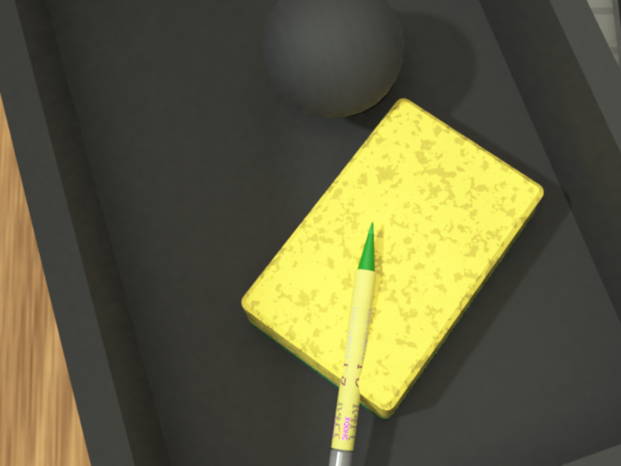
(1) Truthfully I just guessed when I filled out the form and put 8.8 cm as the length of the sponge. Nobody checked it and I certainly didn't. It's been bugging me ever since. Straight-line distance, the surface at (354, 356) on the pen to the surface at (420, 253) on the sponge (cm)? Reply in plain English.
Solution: Straight-line distance, the surface at (354, 356) on the pen to the surface at (420, 253) on the sponge: 4.5 centimeters.
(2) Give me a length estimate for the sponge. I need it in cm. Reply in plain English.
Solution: The overall length of the sponge works out to 10.3 centimeters.
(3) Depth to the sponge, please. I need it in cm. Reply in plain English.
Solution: Seen from the camera, the sponge lies at a depth of 36.4 centimeters.
